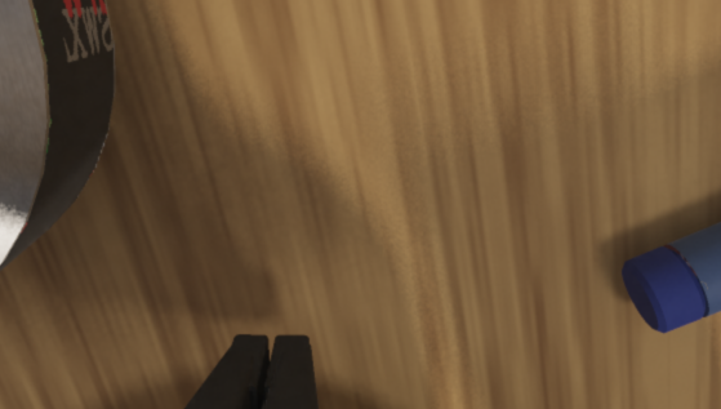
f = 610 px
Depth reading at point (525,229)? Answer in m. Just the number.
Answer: 0.12
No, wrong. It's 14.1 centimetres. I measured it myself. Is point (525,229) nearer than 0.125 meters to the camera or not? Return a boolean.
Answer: False
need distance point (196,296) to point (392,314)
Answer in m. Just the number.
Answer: 0.047
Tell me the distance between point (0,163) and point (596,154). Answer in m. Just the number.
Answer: 0.115
